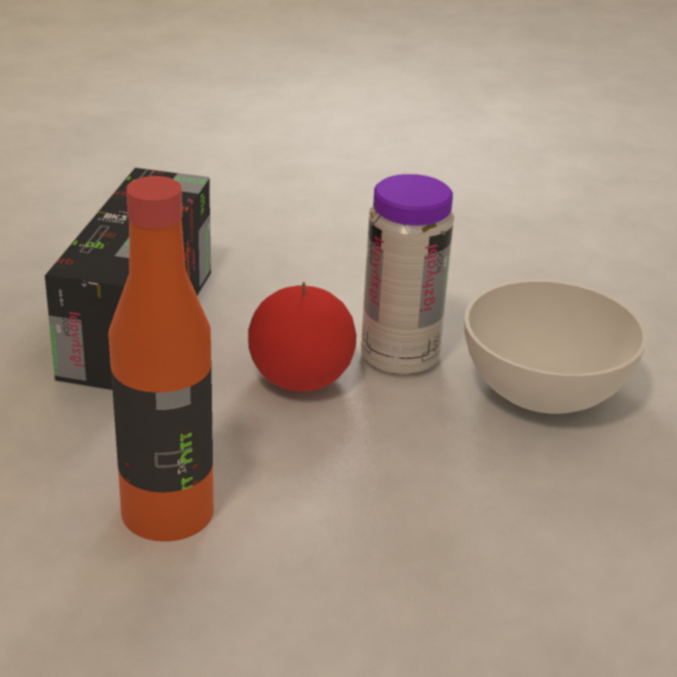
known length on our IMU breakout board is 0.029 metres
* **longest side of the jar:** 0.149 metres
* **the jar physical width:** 0.06 metres
